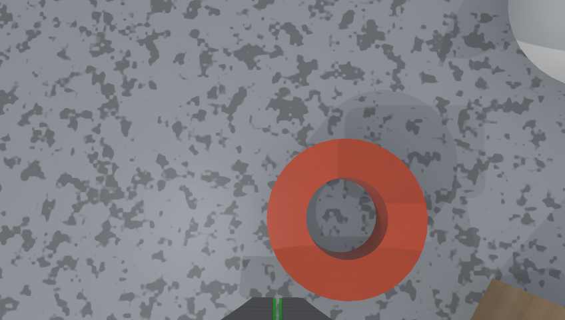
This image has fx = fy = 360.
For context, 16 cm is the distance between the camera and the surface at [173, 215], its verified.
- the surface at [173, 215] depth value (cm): 16
